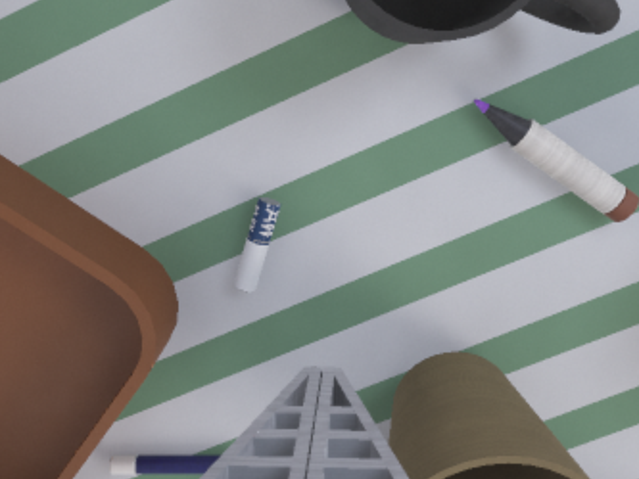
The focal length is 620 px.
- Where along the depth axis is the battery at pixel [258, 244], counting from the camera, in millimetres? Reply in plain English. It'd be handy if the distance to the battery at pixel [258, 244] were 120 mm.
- The depth is 285 mm.
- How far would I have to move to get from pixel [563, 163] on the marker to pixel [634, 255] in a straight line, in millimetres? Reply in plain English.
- About 66 mm, straight-line.
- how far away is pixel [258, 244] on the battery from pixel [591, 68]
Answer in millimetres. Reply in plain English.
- That's roughly 166 mm.
